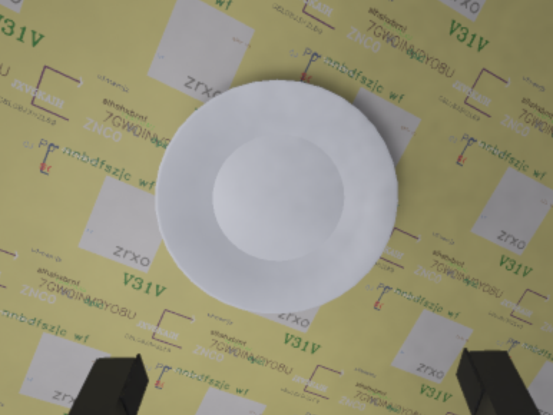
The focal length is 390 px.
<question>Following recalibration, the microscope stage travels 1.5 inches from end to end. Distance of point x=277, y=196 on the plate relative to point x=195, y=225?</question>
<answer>It comes to 3 inches.</answer>
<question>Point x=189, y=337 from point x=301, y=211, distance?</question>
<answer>Around 6.6 inches.</answer>
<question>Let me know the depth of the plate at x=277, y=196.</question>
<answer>I'd say 14 inches.</answer>
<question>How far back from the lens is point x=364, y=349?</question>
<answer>Roughly 16.1 inches from the viewpoint.</answer>
